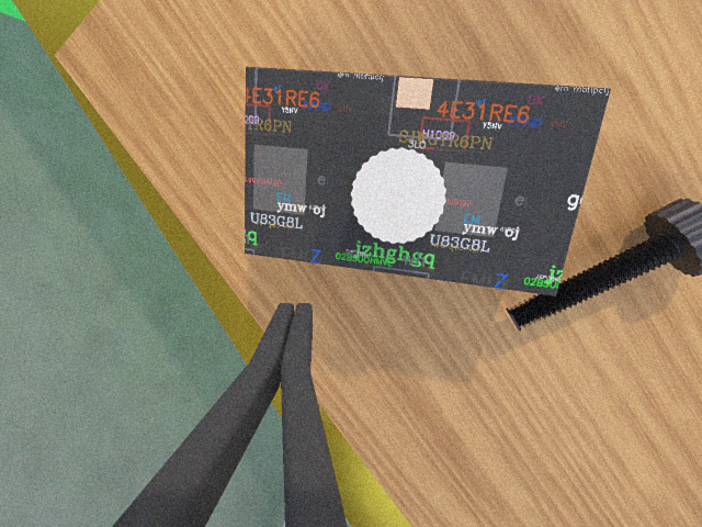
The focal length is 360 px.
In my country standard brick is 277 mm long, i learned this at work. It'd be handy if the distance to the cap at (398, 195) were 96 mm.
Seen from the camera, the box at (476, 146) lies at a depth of 112 mm.
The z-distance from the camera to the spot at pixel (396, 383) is 196 mm.
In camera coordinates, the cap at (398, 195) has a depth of 105 mm.
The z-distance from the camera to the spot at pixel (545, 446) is 191 mm.
